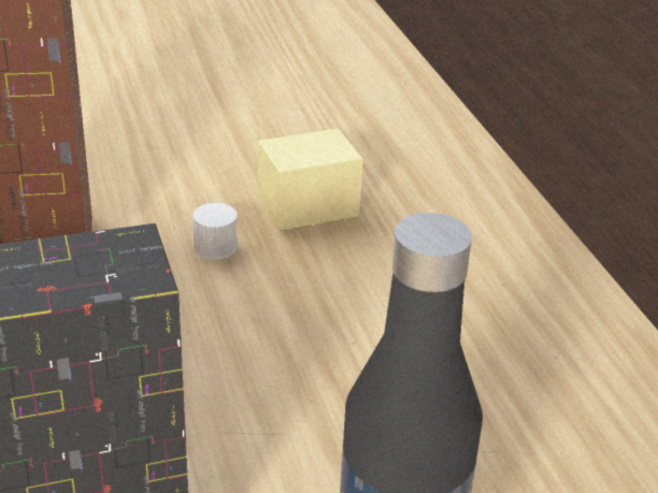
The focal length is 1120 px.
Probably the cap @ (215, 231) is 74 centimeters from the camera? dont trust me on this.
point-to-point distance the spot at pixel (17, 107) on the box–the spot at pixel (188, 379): 20 centimeters.
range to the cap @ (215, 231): 80 centimeters.
